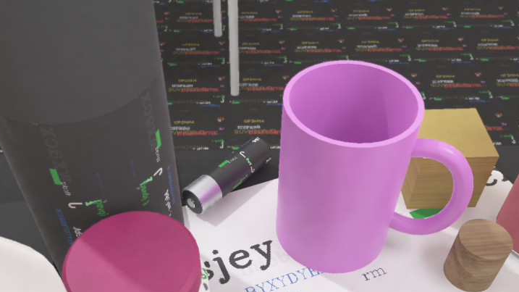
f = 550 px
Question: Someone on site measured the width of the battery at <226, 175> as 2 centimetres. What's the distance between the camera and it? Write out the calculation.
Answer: Actual size ~ 2.0 cm (your figure)
Endpoints: (217, 163), (235, 186)
Size in pixels = sqrt((235 - 217)**2 + (186 - 163)**2) = 29 px
Depth = focal length * actual size / size in pixels = 550 * 2.0 / 29 = 37.9 cm
